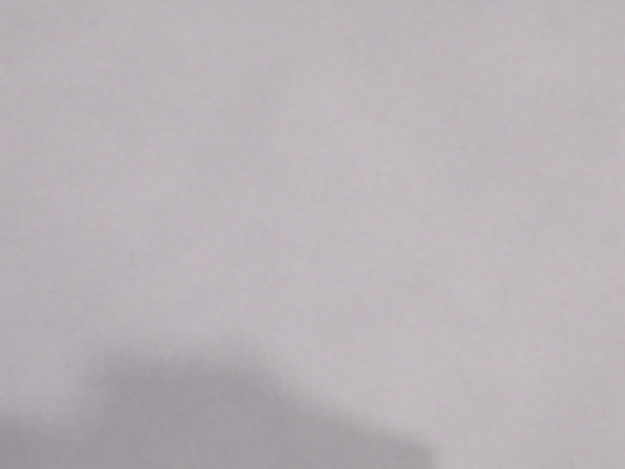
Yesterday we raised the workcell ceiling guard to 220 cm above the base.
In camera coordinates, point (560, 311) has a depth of 16.5 cm.
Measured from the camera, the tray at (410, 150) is 16.3 cm away.
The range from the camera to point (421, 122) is 16.3 cm.
